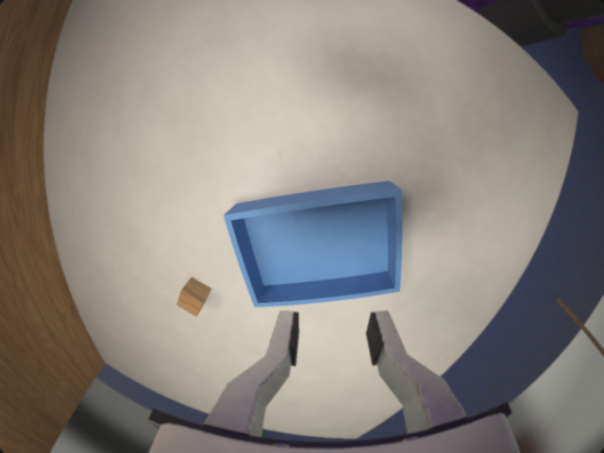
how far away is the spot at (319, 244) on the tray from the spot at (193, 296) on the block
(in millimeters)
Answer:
My estimate is 162 millimeters.
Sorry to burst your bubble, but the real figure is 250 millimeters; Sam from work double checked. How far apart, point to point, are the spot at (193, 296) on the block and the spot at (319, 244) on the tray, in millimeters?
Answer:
Based on your figure, 250 millimeters.
